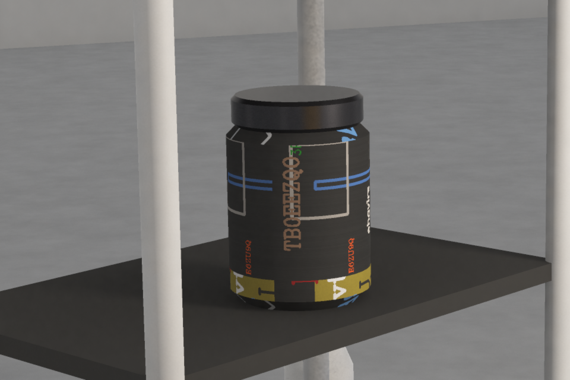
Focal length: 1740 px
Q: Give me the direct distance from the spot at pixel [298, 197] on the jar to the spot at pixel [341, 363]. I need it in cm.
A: Approx. 29.8 centimetres.
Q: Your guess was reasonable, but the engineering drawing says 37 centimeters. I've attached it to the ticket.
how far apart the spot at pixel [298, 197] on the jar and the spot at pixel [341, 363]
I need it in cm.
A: 37 centimetres.
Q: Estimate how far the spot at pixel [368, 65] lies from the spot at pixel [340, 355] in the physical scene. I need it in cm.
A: Approx. 280.4 centimetres.
